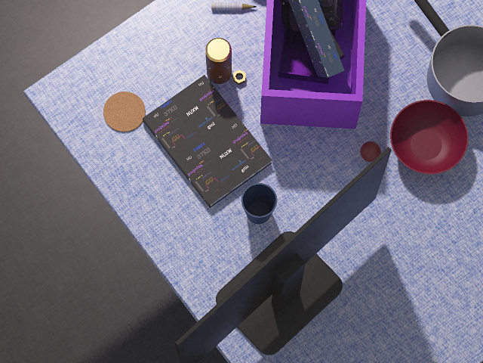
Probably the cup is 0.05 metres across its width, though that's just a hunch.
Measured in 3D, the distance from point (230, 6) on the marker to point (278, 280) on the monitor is 0.7 metres.
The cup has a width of 0.07 metres.
